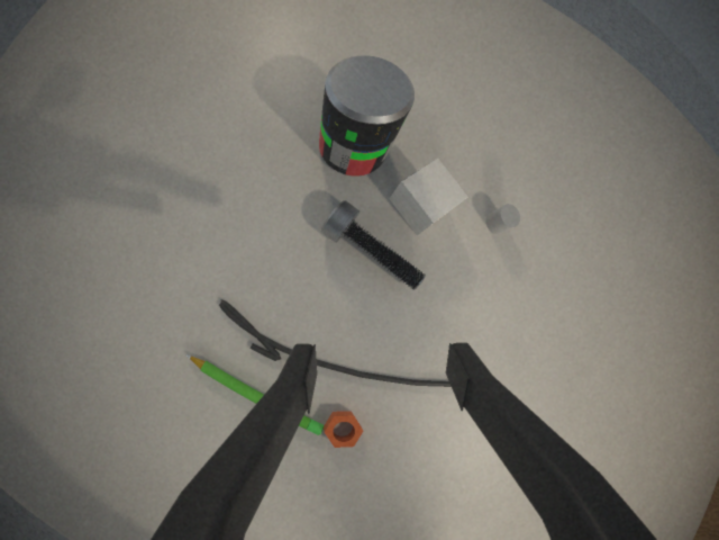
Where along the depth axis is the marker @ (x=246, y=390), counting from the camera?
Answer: 0.28 m.
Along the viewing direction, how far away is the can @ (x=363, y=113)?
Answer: 0.23 m.
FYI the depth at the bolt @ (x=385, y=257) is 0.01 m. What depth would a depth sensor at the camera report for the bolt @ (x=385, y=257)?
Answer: 0.01 m can't be right. It looks like about 0.31 m.
